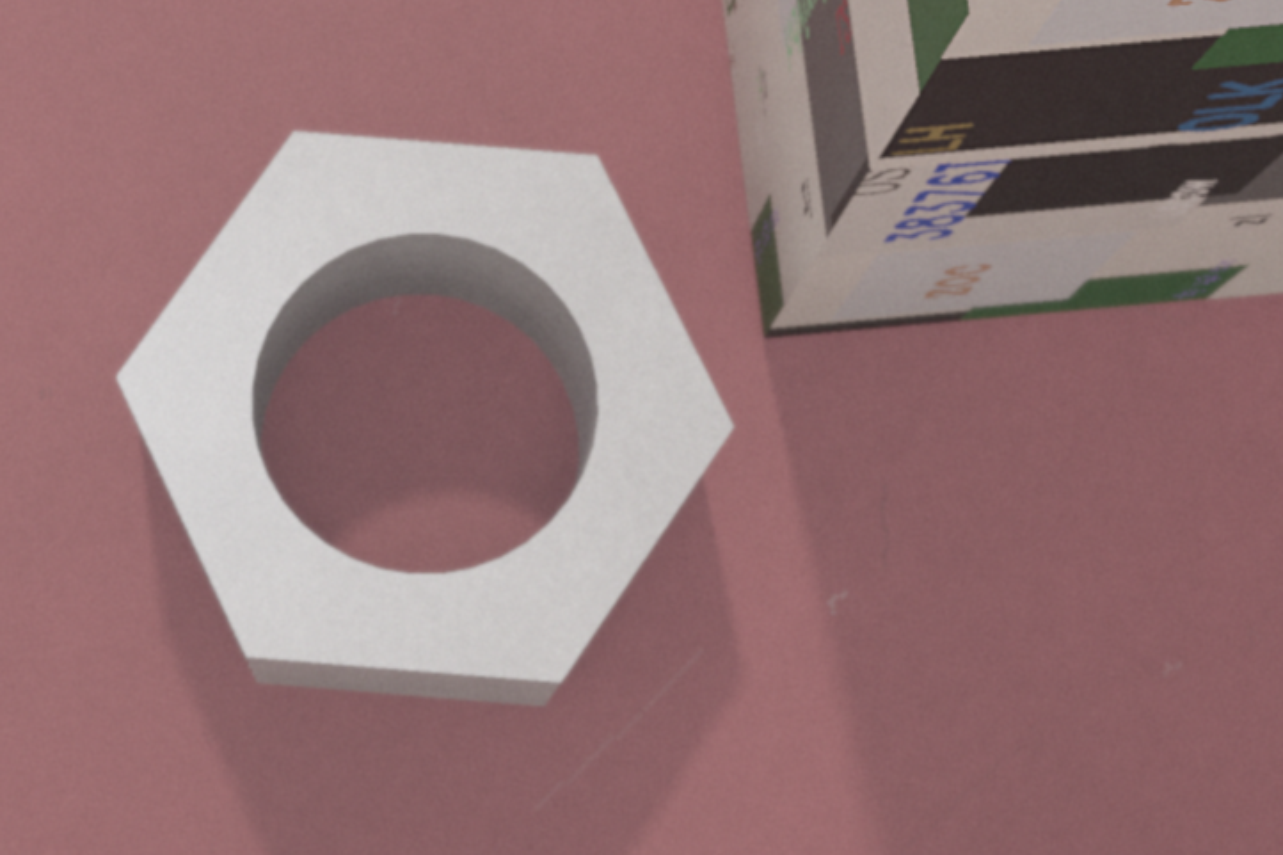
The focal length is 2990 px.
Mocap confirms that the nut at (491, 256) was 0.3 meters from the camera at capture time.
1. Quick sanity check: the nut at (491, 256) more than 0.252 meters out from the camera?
yep
